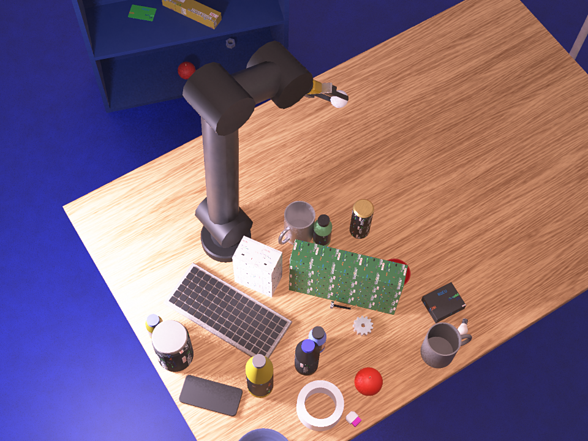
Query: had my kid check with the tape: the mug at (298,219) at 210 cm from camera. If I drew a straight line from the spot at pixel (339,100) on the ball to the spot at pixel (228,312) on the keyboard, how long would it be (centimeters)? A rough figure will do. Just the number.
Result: 52
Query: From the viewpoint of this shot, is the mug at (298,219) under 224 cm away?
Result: yes
